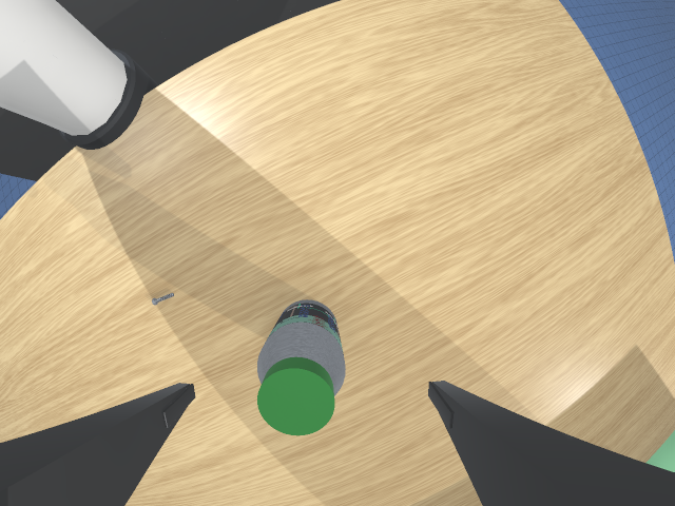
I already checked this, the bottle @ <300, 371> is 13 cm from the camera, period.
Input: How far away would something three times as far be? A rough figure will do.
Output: 39 cm.
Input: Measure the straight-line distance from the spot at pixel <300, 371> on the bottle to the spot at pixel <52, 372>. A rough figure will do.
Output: About 32 cm.
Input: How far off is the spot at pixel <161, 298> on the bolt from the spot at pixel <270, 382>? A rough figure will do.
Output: About 17 cm.
